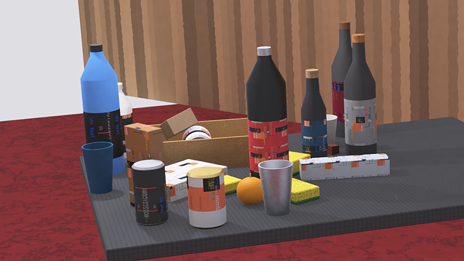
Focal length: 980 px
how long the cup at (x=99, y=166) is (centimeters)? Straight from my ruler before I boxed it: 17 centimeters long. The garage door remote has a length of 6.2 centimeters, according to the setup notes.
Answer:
It's 17 cm long.
